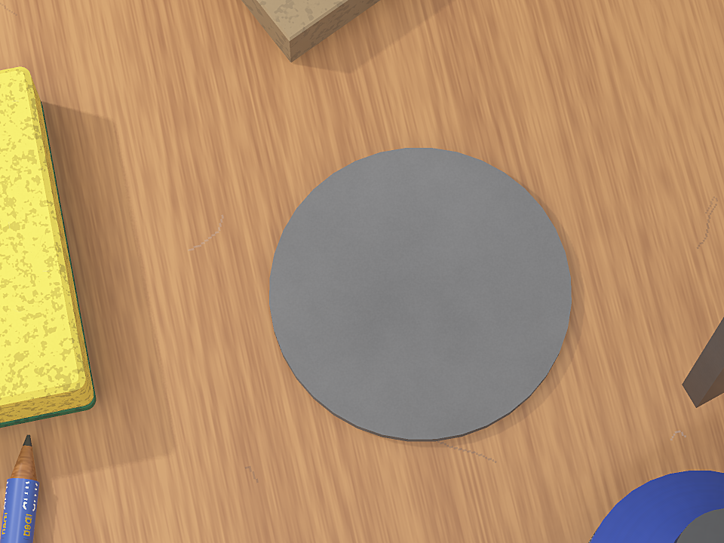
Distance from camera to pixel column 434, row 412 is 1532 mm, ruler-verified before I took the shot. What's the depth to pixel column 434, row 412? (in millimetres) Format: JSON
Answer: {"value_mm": 1532}
